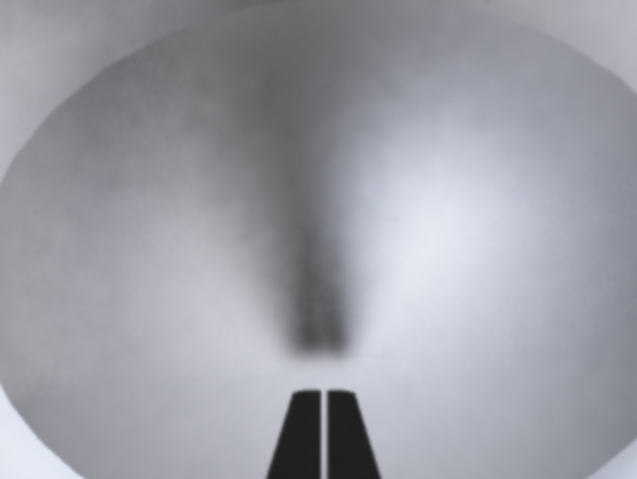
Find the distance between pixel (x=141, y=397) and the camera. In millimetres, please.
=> Close to 158 mm.
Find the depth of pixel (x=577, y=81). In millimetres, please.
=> About 121 mm from the camera.
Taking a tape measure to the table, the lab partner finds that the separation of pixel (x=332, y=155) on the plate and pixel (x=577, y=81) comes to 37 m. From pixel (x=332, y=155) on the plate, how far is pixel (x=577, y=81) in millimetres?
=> I think there's been a mix-up: it looks like 37 mm, not 37 m.
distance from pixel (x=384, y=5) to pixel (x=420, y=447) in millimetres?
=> Somewhere around 91 mm.
